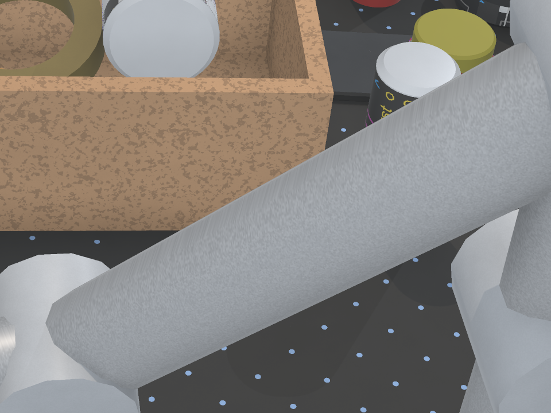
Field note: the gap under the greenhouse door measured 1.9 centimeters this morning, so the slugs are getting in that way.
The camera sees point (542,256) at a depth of 60 centimeters.
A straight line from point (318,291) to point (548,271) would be 10.4 centimeters long.
